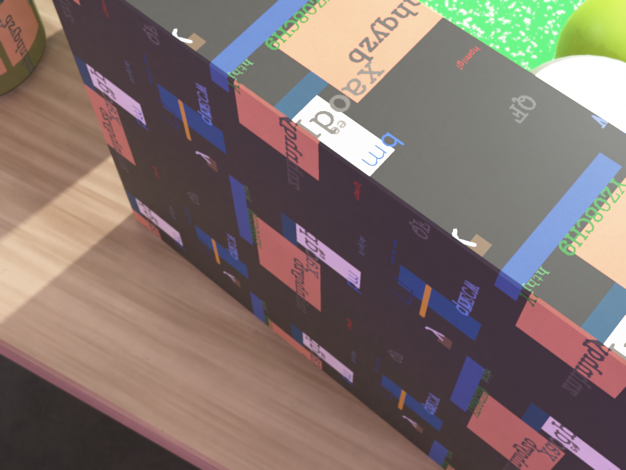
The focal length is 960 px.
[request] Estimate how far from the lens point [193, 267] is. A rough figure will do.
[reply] 18 inches
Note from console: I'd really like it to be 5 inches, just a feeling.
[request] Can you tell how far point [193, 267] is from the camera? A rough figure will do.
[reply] 18 inches
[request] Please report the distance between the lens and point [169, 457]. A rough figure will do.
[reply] 48 inches
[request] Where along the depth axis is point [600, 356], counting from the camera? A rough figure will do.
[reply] 9 inches
